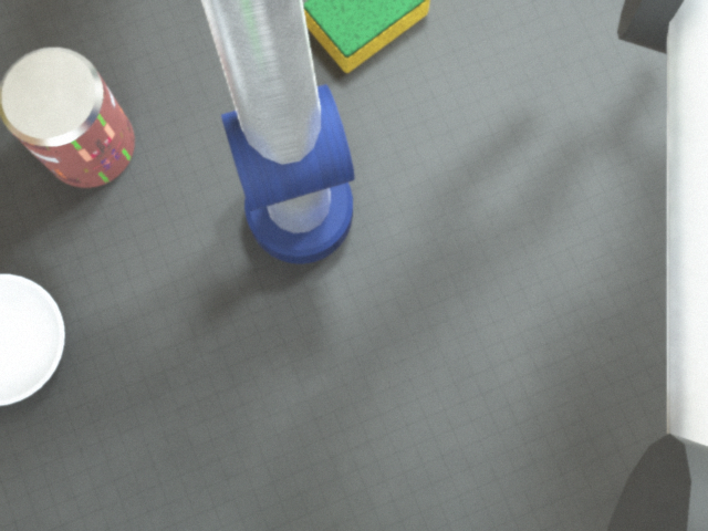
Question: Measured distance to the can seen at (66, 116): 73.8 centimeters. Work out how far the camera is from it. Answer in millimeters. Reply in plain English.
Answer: The z-distance from the camera to the can seen at (66, 116) is 738mm.

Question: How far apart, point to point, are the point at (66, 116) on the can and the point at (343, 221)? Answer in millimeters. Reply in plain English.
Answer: Between the point at (66, 116) on the can and the point at (343, 221), the distance is 238mm.

